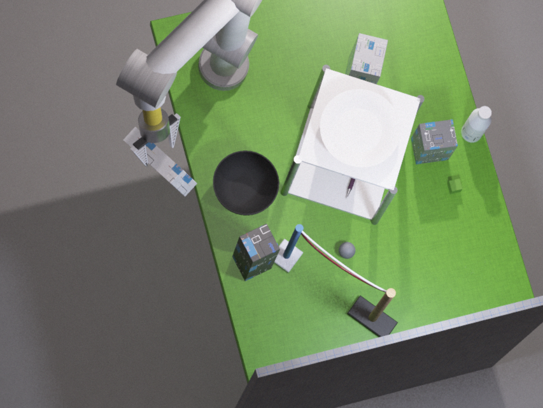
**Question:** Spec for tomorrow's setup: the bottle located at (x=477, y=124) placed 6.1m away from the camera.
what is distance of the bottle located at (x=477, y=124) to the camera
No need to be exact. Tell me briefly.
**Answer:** Roughly 4.9m.

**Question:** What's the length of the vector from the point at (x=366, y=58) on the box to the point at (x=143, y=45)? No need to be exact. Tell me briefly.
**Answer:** Roughly 1m in a straight line.

